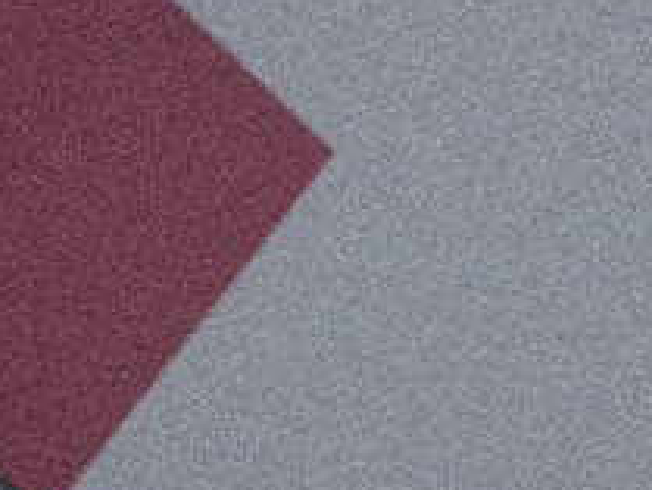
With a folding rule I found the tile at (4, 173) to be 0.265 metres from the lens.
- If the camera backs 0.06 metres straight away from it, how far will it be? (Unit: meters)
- 0.325 metres
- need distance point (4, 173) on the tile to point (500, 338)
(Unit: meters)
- ~0.135 metres
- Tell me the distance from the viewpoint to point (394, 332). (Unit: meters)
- ~0.309 metres
